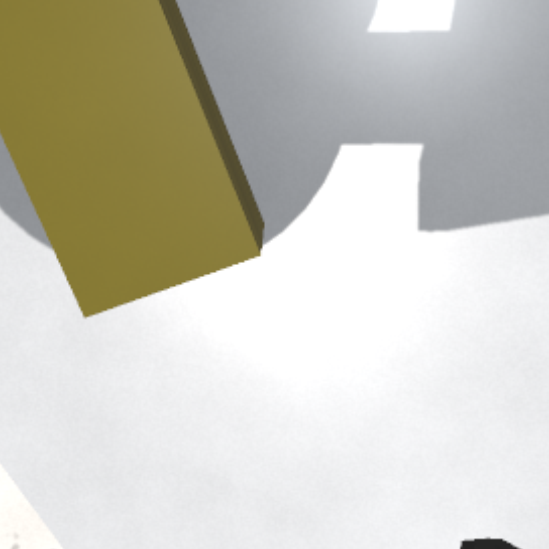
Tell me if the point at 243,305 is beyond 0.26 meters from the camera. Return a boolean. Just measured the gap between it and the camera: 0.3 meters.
true
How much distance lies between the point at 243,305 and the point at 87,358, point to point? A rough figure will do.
0.05 meters
